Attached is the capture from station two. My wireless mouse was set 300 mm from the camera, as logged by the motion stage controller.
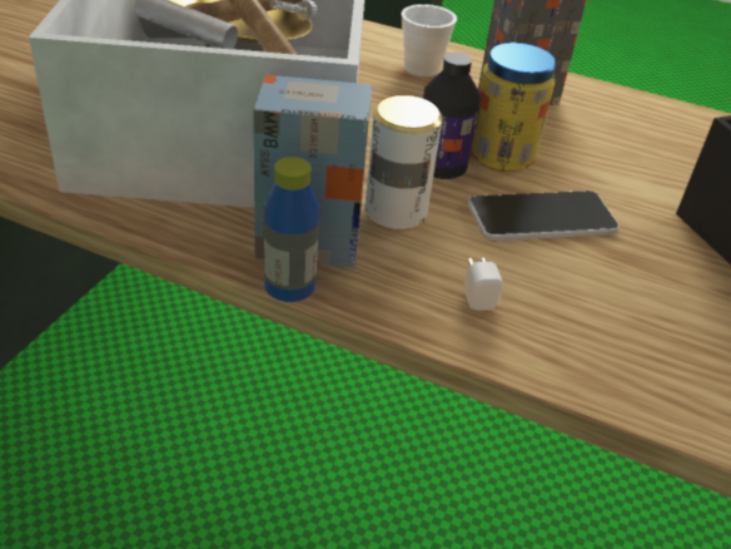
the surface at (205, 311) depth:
1629 mm
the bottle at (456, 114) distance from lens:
853 mm
